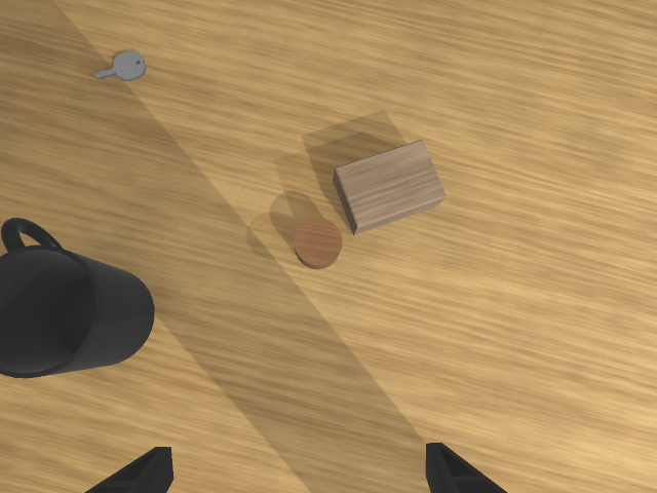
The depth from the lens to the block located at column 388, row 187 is 361 millimetres.
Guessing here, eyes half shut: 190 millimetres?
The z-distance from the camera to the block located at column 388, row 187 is 361 millimetres.
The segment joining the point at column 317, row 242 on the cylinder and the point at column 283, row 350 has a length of 90 millimetres.
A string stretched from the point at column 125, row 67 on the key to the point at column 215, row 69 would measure 76 millimetres.
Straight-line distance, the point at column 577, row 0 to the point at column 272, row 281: 394 millimetres.
